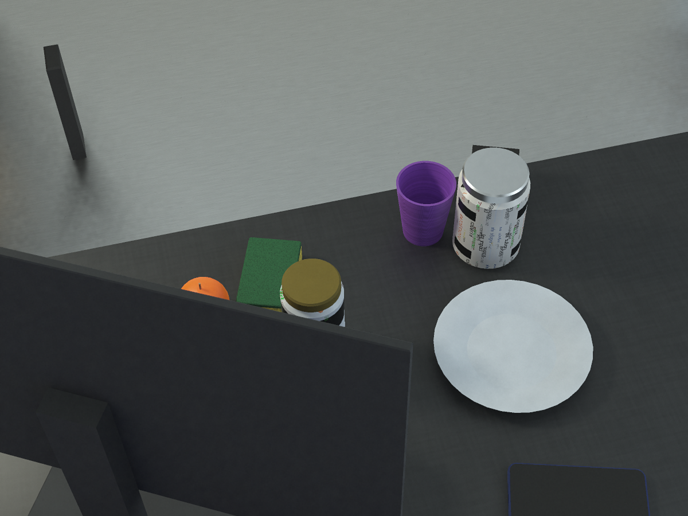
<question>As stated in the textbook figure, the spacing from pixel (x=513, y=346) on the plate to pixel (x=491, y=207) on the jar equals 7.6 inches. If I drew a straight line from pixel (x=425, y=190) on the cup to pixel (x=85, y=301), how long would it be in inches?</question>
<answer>30.2 inches.</answer>
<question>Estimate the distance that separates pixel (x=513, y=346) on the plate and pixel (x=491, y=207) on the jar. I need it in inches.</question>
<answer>7.6 inches.</answer>
